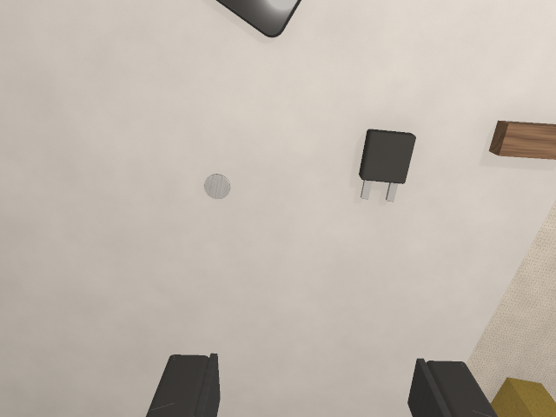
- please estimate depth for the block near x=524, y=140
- 272 millimetres
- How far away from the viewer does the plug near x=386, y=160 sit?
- 284 millimetres
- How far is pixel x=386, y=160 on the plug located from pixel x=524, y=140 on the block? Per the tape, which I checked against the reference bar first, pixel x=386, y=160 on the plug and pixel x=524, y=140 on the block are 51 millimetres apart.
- 51 millimetres
